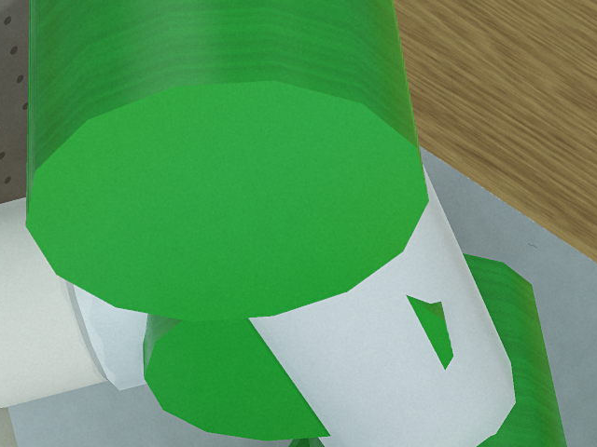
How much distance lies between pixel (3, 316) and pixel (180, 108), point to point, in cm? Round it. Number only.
18
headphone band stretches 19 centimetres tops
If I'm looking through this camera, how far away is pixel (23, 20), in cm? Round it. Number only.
105
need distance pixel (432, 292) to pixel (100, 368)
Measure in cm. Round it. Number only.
12
